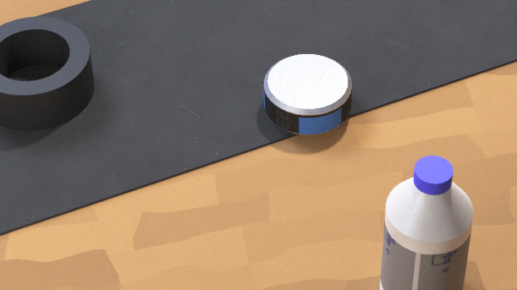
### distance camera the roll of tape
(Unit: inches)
roughly 49.8 in

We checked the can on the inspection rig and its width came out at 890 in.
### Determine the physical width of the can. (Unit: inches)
It looks closer to 3.3 in, so I'd double-check that 890 in.

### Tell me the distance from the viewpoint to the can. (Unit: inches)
roughly 50 in

